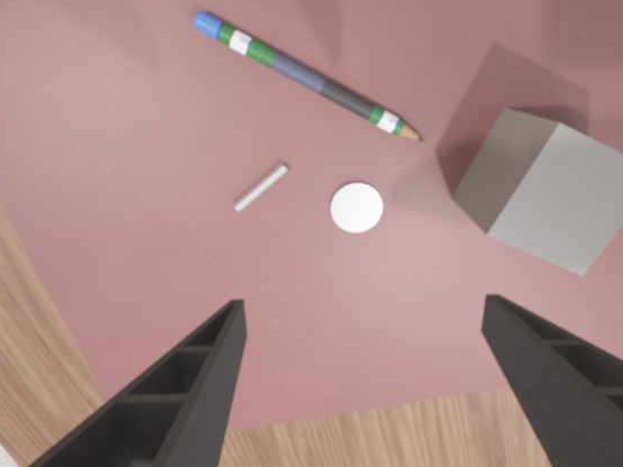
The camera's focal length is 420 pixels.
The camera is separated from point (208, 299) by 8.7 inches.
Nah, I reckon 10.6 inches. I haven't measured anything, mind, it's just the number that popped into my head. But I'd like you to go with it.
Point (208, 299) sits 8.7 inches from the camera.
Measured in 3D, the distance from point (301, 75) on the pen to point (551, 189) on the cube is 4.1 inches.
